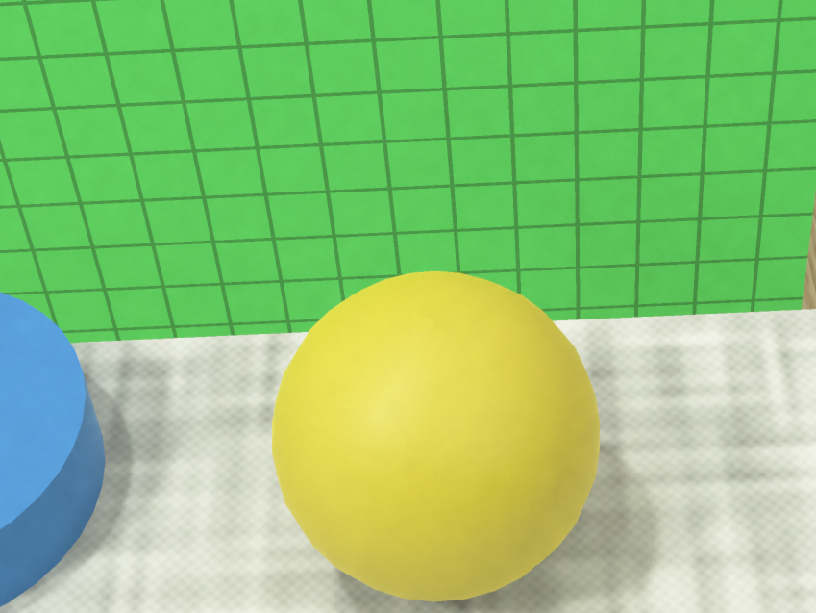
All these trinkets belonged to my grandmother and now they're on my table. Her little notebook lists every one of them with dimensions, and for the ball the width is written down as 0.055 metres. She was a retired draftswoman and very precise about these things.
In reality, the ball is 0.055 metres wide.
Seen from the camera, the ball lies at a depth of 0.298 metres.
